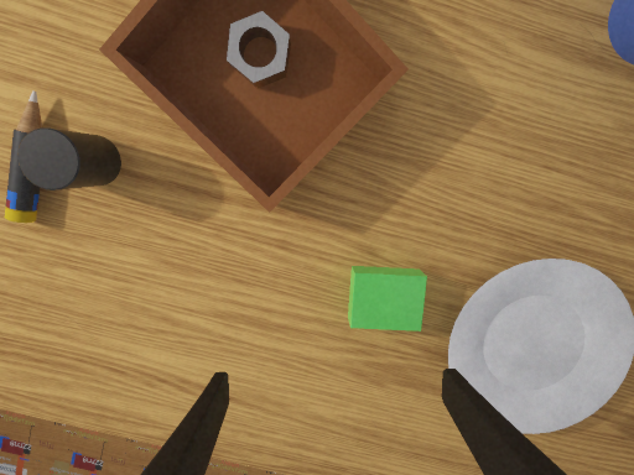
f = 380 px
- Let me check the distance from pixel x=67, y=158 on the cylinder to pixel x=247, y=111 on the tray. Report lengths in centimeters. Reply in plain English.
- Between pixel x=67, y=158 on the cylinder and pixel x=247, y=111 on the tray, the distance is 11.8 centimeters.
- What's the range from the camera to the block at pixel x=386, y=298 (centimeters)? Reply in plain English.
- The distance from the camera to the block at pixel x=386, y=298 is 28.6 centimeters.
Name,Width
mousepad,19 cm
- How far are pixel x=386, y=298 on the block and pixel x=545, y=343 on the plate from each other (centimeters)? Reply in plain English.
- The straight-line distance between pixel x=386, y=298 on the block and pixel x=545, y=343 on the plate is 14.4 centimeters.
